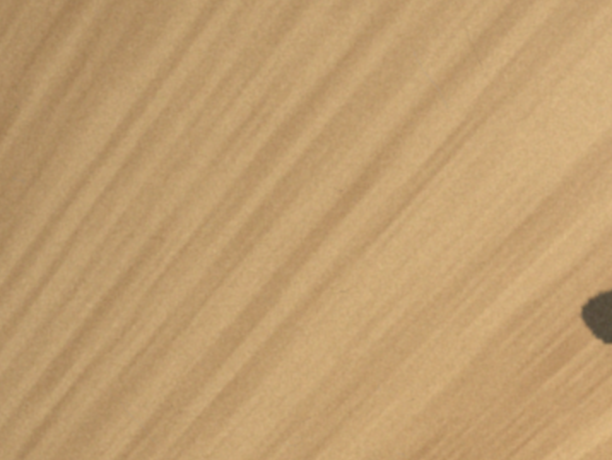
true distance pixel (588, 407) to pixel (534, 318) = 4.1 cm
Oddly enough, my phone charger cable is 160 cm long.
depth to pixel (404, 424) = 31.4 cm
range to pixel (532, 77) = 26.4 cm
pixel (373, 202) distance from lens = 28.4 cm
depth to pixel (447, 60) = 26.5 cm
